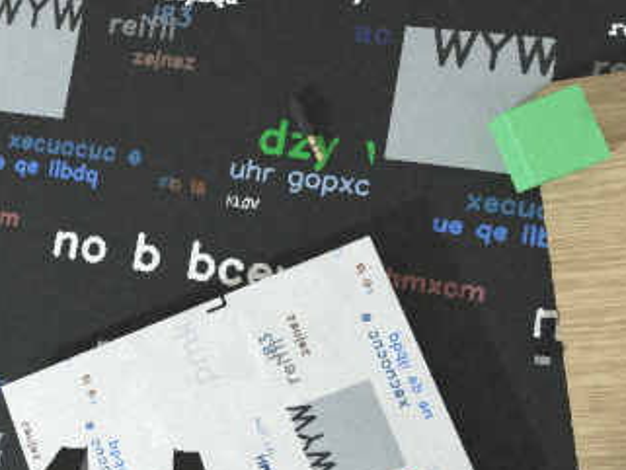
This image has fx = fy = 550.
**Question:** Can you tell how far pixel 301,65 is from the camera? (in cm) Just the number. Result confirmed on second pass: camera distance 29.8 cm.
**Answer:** 29.8

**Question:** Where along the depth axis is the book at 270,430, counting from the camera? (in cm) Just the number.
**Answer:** 25.3

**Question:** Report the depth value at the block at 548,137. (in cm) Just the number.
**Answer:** 27.8

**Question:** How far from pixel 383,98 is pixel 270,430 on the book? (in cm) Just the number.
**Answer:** 17.5

